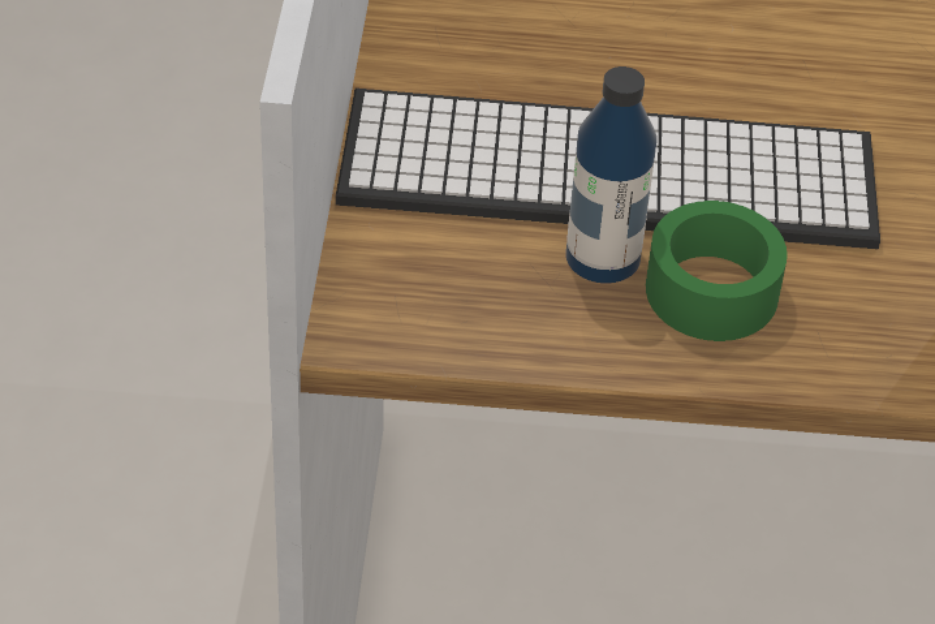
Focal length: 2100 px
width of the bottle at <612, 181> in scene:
0.06 meters.
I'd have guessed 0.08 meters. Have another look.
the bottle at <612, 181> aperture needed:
0.06 meters.
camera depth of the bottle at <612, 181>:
1.55 meters.
